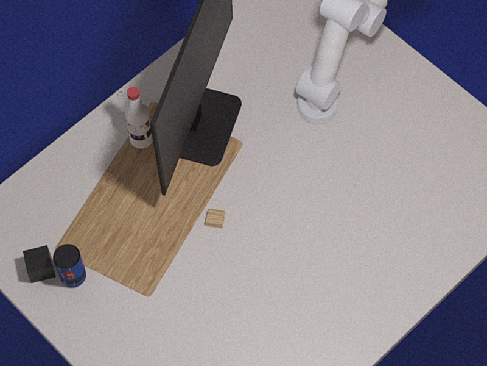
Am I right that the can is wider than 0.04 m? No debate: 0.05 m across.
Yes
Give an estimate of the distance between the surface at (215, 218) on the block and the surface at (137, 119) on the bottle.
0.24 m
